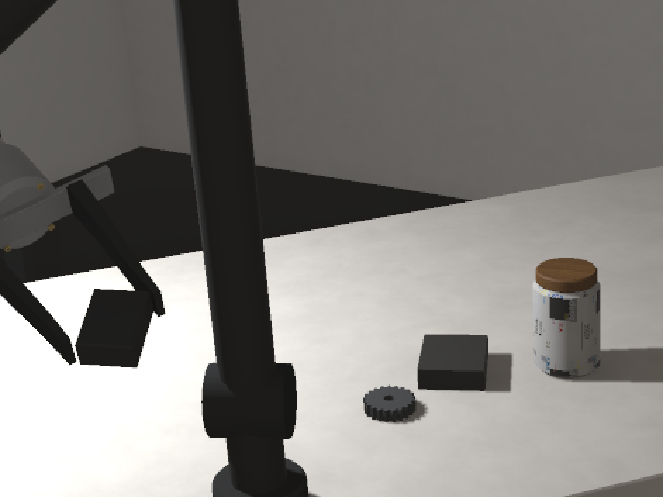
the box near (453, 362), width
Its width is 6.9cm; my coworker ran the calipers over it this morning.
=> 6.9cm
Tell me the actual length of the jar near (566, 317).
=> 12.5cm
